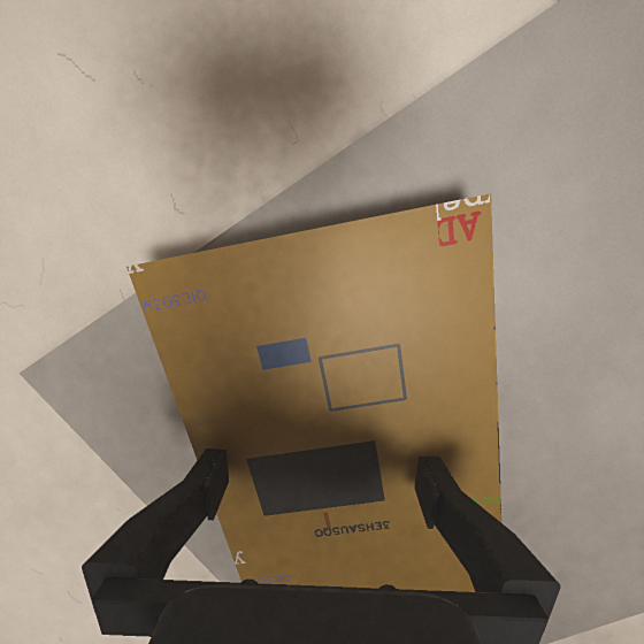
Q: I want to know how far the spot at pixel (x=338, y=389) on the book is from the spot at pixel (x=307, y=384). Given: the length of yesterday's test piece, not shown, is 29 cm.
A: It's about 1.2 cm.
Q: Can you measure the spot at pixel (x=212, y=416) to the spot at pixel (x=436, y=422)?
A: 9.2 cm or so.
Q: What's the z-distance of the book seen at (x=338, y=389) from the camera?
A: Somewhere near 12.1 cm.
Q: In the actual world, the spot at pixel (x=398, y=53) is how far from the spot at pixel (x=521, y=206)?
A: About 7.3 cm.
